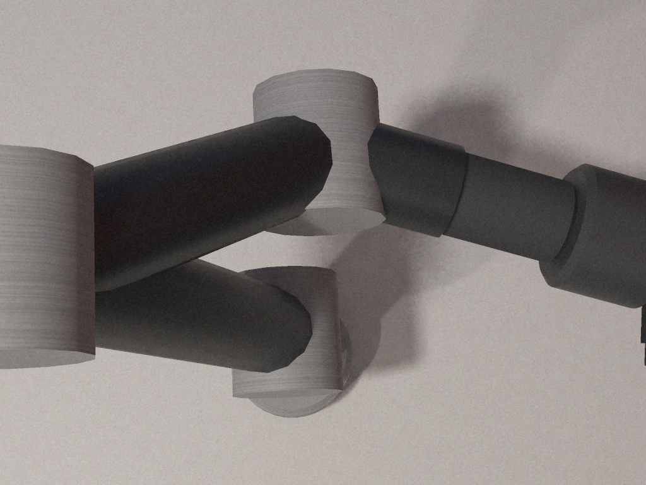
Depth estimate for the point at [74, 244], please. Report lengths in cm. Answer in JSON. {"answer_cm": 37.7}
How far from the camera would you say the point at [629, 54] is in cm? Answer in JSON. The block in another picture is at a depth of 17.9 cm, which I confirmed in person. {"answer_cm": 82.5}
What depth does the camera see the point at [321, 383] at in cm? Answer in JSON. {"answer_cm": 60.7}
